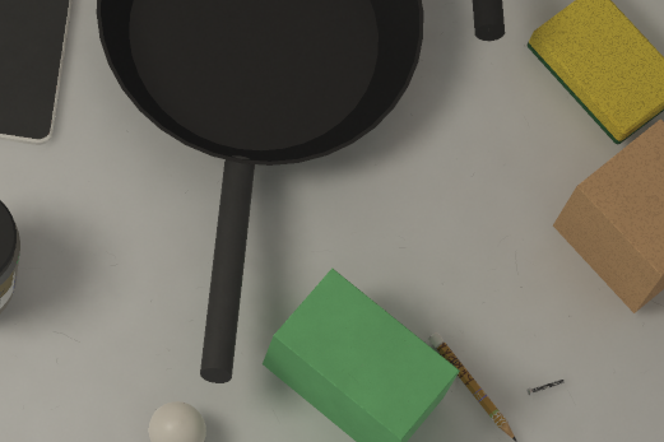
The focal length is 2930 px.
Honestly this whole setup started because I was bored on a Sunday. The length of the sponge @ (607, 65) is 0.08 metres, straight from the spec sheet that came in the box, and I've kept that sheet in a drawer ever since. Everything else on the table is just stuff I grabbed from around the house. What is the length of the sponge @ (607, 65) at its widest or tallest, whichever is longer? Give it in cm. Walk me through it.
True span = 8.0 cm (from the question)
No estimate is needed, so the answer is 8.0 cm.
